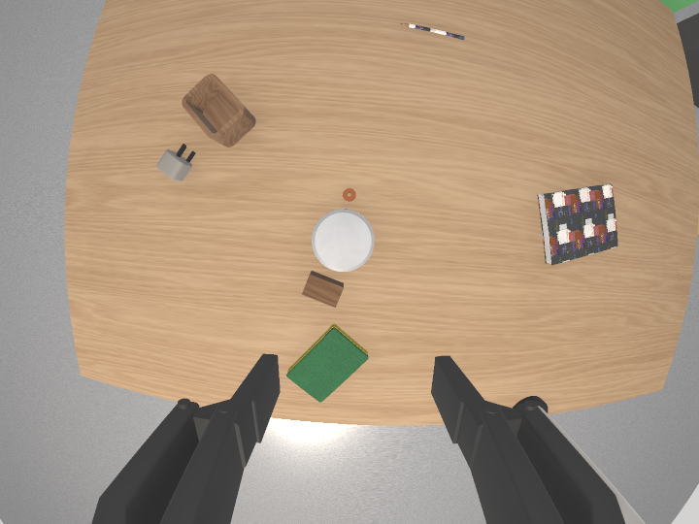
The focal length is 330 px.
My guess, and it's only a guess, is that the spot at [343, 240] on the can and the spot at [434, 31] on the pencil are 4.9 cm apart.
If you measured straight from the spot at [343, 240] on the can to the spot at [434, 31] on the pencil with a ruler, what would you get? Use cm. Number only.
38.9
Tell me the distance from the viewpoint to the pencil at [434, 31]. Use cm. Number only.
44
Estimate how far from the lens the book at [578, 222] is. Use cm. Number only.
47.5
